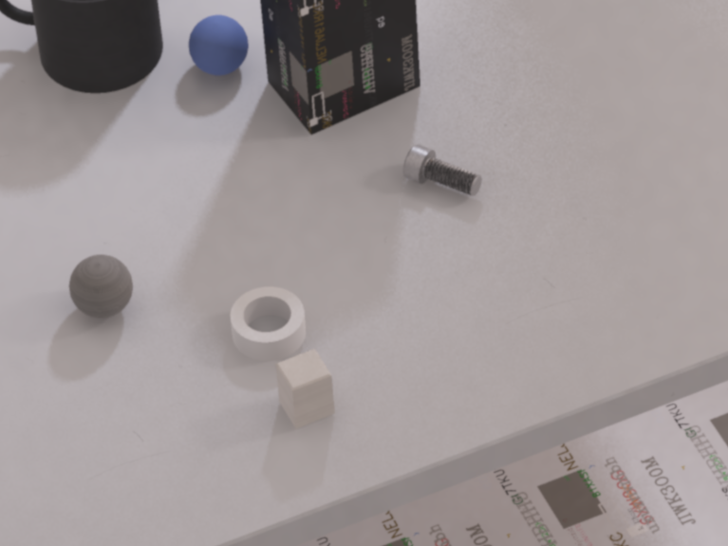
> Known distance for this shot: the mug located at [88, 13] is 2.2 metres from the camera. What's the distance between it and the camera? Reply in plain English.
That's 2.2 metres.
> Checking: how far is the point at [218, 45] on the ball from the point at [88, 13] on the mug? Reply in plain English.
Straight line: 0.08 metres.
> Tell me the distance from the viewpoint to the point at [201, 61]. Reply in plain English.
Depth: 2.24 metres.
